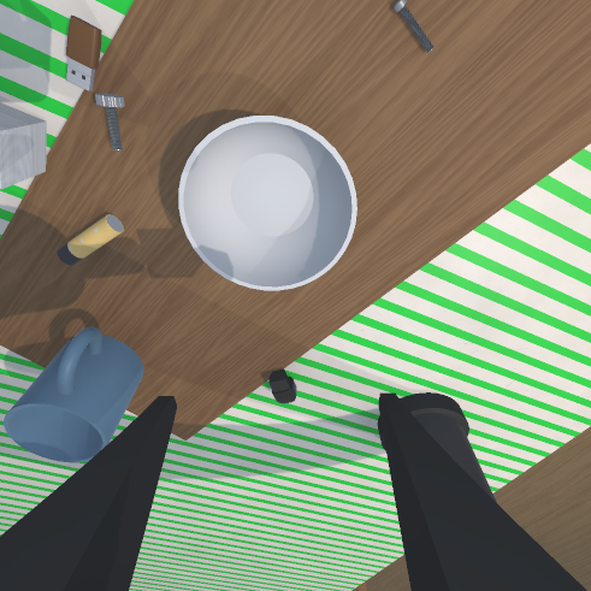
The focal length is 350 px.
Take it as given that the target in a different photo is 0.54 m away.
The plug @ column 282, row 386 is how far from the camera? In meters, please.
0.315

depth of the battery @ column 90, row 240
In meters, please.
0.241

